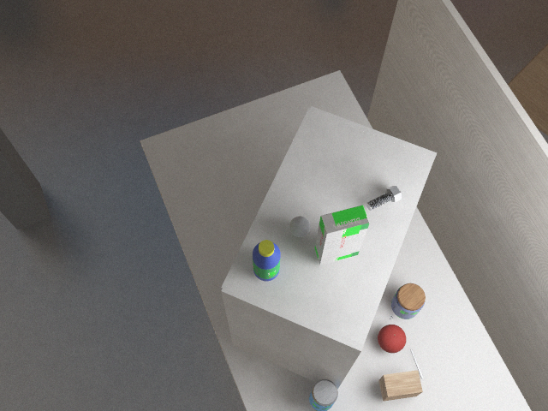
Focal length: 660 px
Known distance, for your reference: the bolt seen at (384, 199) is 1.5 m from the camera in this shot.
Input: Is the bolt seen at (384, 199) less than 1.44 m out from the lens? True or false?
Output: false
